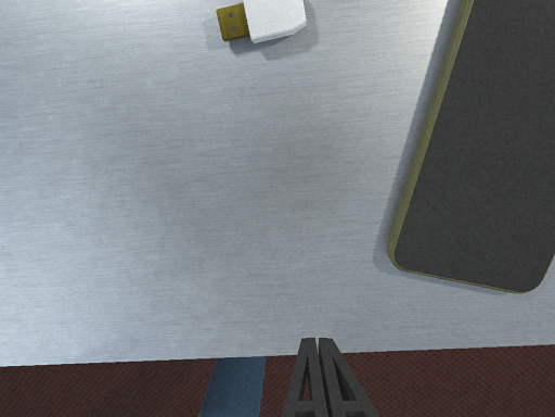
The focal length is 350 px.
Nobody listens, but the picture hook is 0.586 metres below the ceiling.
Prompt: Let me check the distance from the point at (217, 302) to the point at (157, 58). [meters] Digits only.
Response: 0.126

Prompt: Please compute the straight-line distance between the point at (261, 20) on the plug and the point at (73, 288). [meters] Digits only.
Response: 0.17

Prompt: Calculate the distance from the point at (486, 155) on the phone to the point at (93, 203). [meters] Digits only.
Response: 0.189

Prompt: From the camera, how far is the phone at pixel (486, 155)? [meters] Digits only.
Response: 0.156

